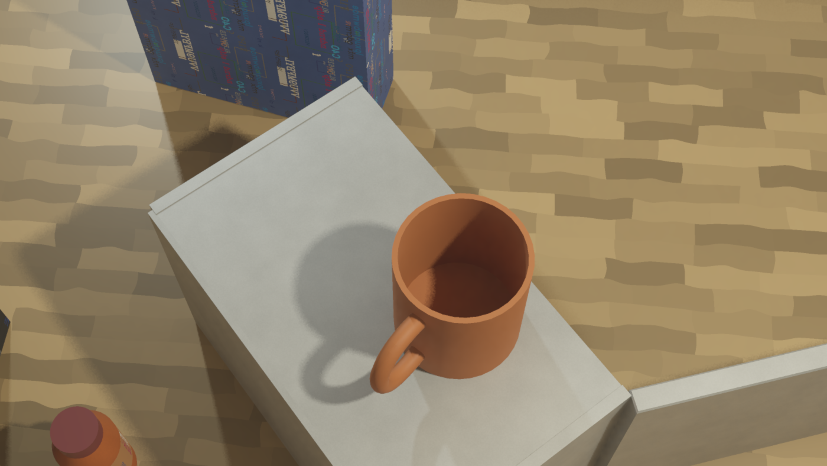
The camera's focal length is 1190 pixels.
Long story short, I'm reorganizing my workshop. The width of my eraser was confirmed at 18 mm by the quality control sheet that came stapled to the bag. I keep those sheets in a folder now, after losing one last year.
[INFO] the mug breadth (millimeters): 68
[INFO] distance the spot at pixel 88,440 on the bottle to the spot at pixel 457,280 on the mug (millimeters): 254
